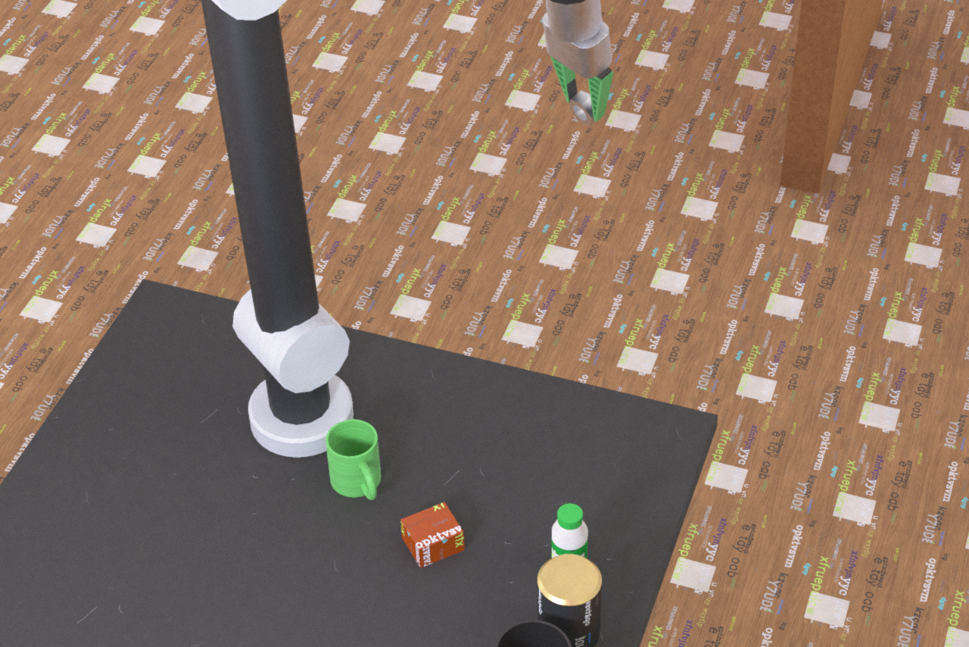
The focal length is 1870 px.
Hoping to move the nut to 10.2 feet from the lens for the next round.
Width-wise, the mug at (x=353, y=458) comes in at 0.2 feet.
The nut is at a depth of 8 feet.
